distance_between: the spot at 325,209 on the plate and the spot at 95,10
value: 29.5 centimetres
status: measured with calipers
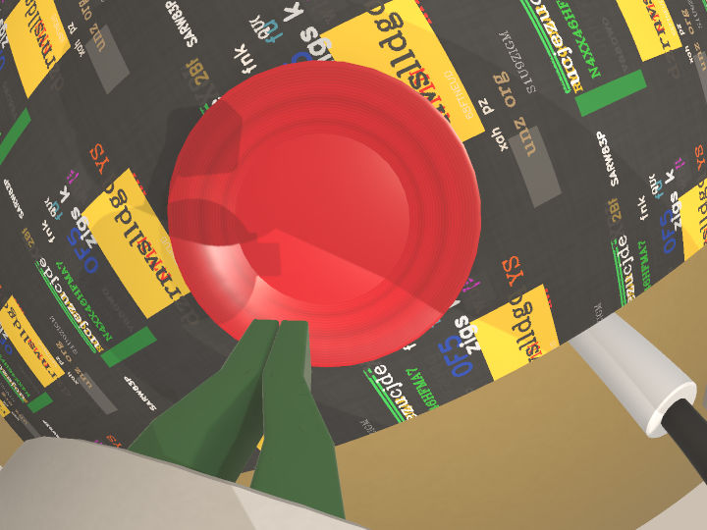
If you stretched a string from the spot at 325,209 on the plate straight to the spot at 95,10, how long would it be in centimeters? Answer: 29.5
